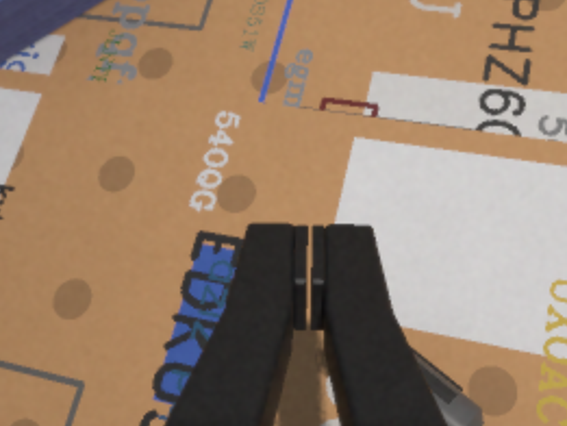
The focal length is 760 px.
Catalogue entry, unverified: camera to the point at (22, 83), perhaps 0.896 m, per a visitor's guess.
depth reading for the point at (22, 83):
0.305 m
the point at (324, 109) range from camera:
0.273 m
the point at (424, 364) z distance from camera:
0.223 m
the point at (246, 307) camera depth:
0.13 m
